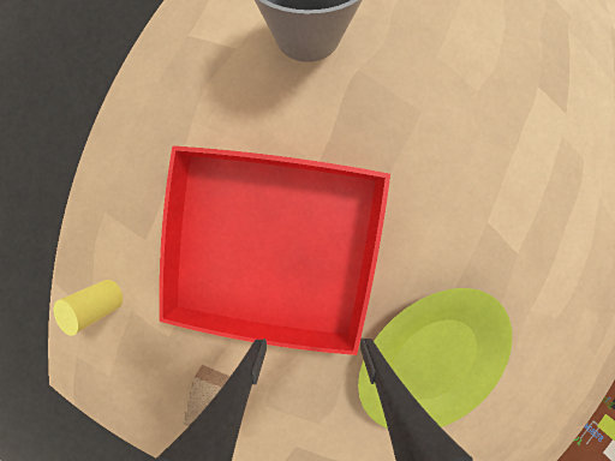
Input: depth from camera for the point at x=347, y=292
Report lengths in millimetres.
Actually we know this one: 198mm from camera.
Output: 198mm
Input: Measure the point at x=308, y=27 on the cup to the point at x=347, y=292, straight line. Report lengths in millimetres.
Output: approximately 170mm
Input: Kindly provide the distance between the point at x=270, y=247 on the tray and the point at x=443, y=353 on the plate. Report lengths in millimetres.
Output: approximately 164mm
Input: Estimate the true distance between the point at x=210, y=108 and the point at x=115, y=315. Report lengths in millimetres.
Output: approximately 188mm
